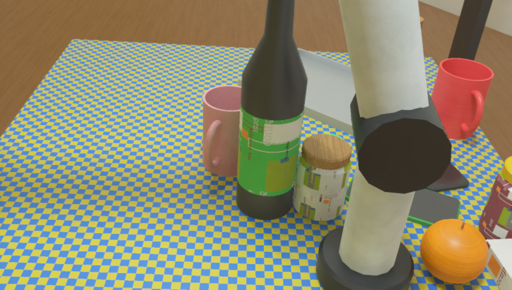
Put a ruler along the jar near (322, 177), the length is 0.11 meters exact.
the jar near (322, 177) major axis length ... 0.11 meters
